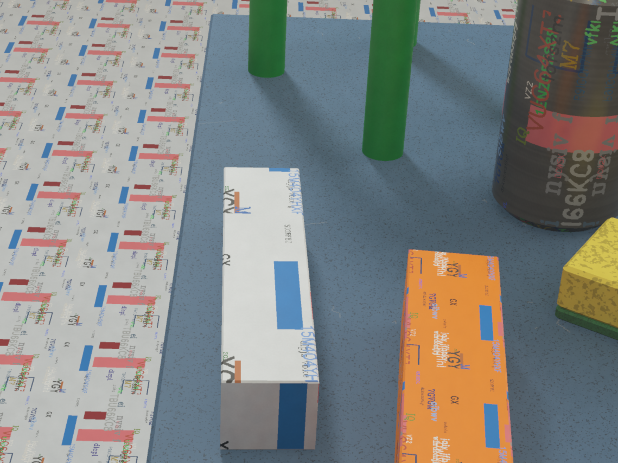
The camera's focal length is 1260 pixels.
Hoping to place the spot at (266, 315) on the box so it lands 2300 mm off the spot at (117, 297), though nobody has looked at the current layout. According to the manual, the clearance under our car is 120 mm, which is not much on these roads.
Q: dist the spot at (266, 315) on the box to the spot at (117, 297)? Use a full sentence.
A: The Euclidean distance from the spot at (266, 315) on the box to the spot at (117, 297) measures 1654 mm.
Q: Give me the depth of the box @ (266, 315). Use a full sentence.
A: Relative to the camera, the box @ (266, 315) sits at a depth of 551 mm.
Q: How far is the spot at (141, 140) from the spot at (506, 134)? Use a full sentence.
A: The 3D distance between the spot at (141, 140) and the spot at (506, 134) comes to 2058 mm.
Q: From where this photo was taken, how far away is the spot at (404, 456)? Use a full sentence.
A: The spot at (404, 456) has a depth from the camera of 465 mm.
